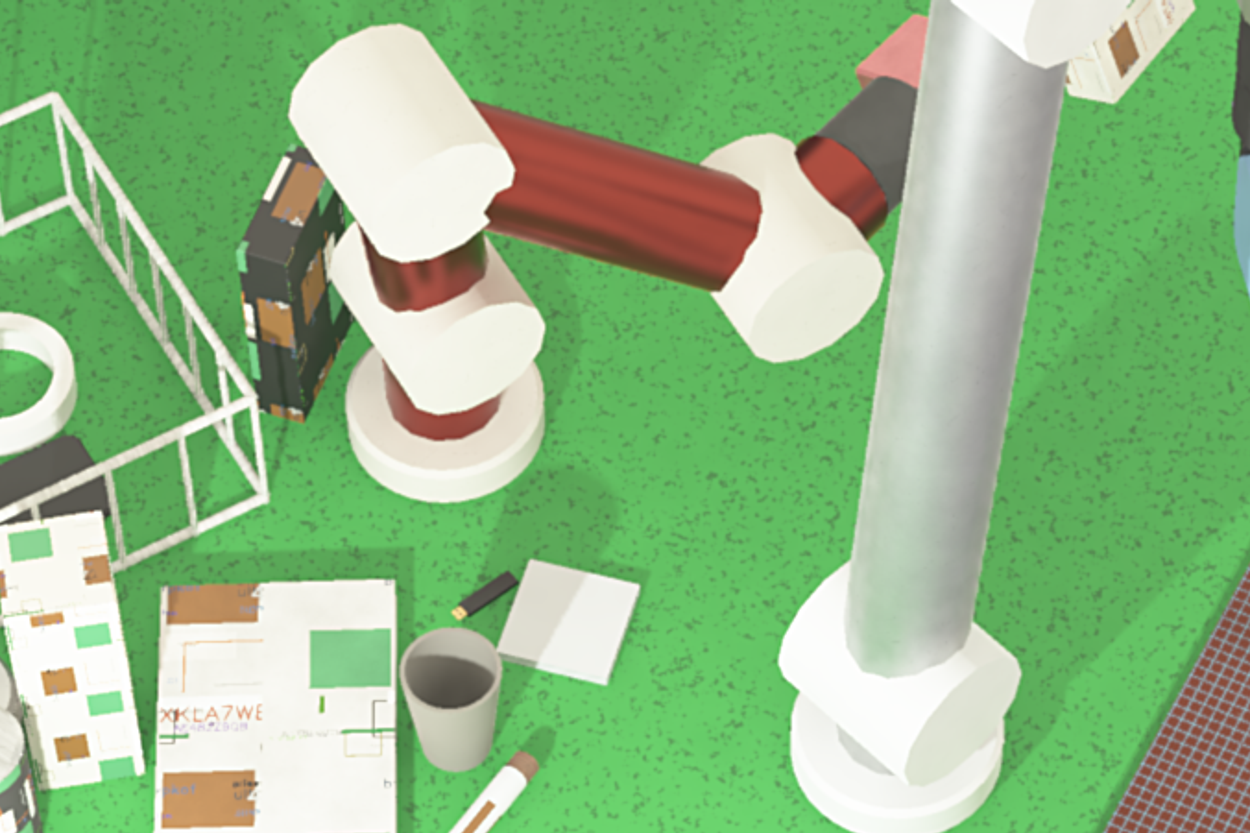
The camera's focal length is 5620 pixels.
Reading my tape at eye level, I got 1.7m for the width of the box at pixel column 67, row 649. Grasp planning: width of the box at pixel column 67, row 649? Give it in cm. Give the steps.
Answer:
1.7m can't be right, so I'll go by the picture.
Depth ≈ 351.9 cm
Edge pixels: (12, 660), (122, 641)
Apparent size = √((122 − 12)² + (660 − 641)²) = 112 px
Real size = depth × apparent size / focal length = 351.9 × 112 / 5620 = 7.0 cm
